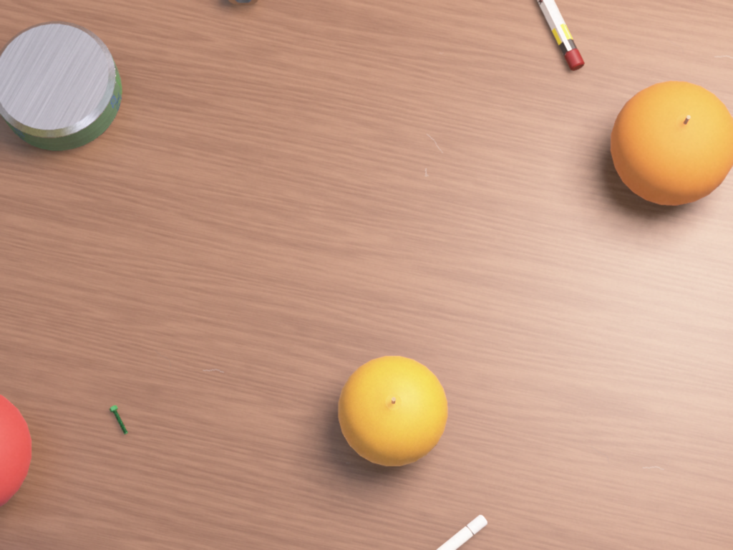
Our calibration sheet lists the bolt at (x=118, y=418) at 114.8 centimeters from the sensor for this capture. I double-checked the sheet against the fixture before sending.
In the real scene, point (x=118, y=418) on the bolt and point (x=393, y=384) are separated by 23.3 centimeters, point to point.
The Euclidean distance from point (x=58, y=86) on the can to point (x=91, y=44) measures 4.5 centimeters.
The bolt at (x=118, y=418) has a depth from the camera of 114.8 centimeters.
